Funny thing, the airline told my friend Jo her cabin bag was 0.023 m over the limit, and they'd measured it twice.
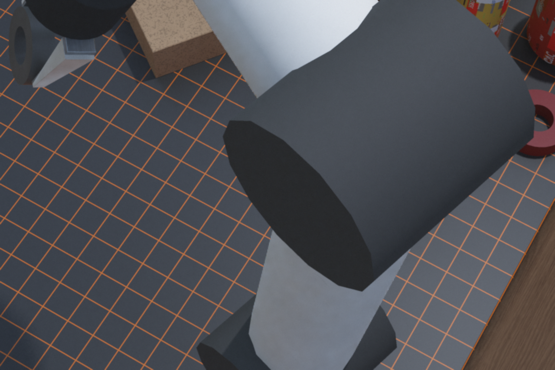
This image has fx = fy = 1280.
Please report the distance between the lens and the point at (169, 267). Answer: Depth: 1.248 m.
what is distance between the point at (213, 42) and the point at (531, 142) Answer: That's roughly 0.341 m.
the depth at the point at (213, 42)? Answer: Approximately 1.334 m.
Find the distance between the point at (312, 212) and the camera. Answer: 0.635 m.
